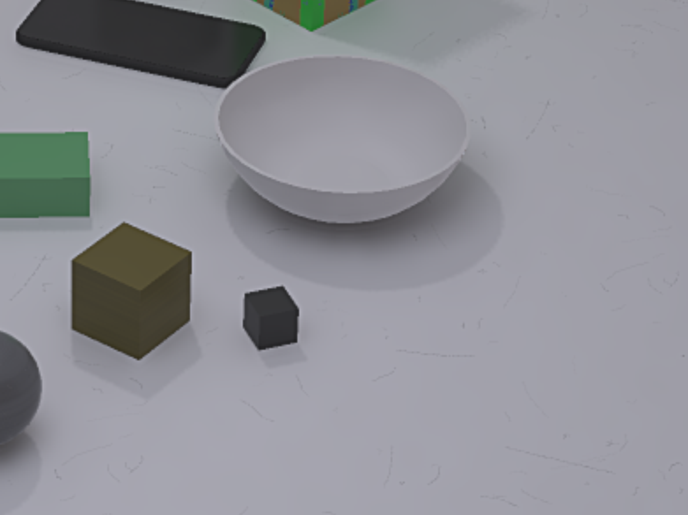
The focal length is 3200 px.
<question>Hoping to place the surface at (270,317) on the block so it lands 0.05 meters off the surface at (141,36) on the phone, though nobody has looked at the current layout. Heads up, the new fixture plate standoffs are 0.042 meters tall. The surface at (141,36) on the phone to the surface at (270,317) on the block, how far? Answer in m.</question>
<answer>~0.35 meters</answer>
